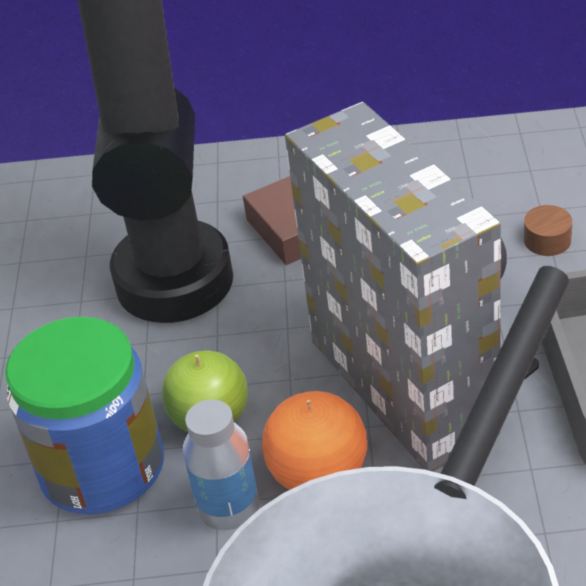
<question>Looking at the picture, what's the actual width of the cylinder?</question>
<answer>Approx. 3.8cm.</answer>
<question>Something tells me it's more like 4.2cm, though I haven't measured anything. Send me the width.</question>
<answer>Approx. 3.8cm.</answer>
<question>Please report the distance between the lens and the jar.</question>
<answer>Approx. 86.2cm.</answer>
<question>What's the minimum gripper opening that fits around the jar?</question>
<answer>Approx. 8.6cm.</answer>
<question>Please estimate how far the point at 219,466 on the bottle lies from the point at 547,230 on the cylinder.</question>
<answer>Approx. 36.2cm.</answer>
